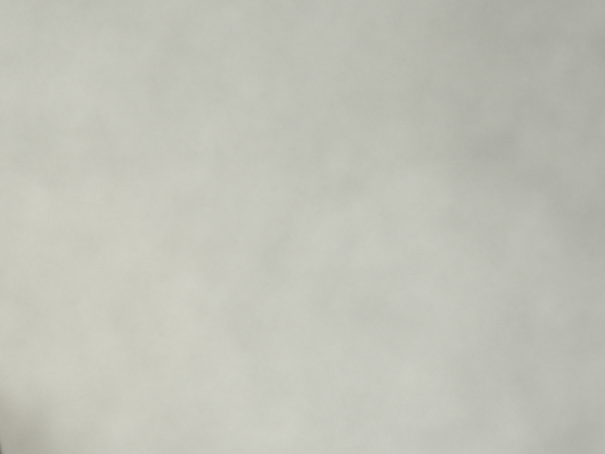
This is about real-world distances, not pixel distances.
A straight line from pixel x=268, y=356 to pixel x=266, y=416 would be 3.6 centimeters long.
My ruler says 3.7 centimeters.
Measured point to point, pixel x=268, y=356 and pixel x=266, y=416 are 3.7 centimeters apart.
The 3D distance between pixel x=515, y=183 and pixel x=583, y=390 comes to 13.3 centimeters.
